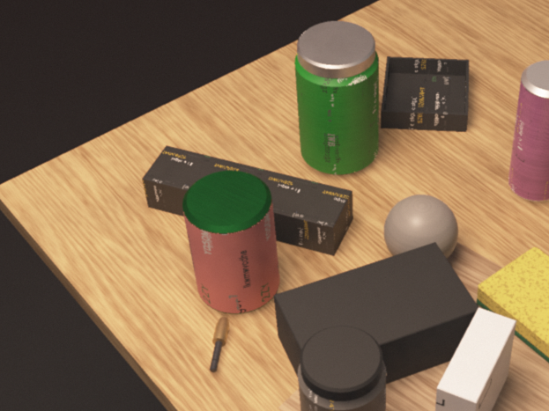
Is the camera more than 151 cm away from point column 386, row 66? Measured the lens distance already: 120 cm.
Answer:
No
